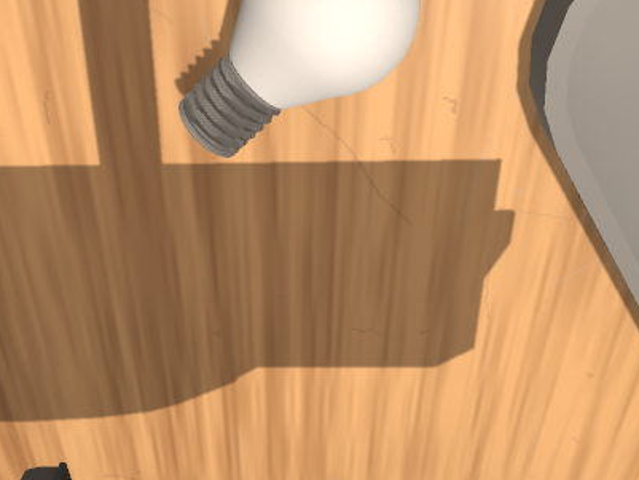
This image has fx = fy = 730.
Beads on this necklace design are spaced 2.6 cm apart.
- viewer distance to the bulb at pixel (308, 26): 13 cm
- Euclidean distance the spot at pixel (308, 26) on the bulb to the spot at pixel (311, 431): 14.9 cm
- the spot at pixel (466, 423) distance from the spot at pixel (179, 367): 9.4 cm
